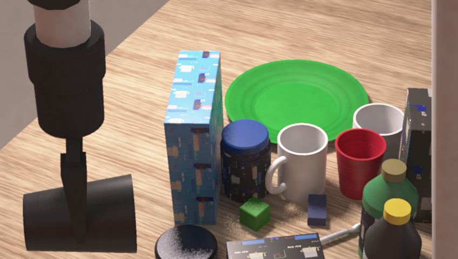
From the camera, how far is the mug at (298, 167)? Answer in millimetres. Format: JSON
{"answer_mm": 1148}
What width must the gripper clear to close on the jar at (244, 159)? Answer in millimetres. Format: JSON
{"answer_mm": 71}
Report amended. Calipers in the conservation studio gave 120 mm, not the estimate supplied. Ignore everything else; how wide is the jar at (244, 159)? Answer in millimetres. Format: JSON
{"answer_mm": 120}
